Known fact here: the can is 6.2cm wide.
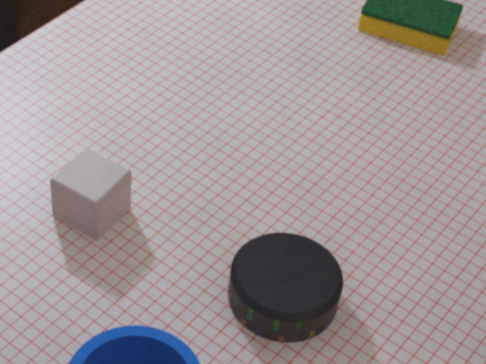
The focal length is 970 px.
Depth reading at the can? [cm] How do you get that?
Real size ≈ 6.2 cm (given)
Edges: (230, 279), (339, 295)
Size in pixels = √((339 - 230)² + (295 - 279)²) = 110 px
Distance from the camera = focal length × real size / size in pixels = 970 × 6.2 / 110 = 54.7 cm
